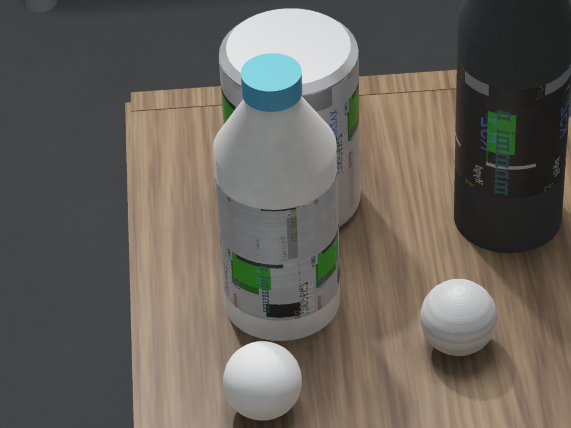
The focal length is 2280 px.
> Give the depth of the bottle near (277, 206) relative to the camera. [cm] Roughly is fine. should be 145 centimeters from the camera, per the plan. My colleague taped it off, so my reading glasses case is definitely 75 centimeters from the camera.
Its depth is about 113 centimeters.
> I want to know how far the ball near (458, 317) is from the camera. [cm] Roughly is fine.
Roughly 116 centimeters from the viewpoint.
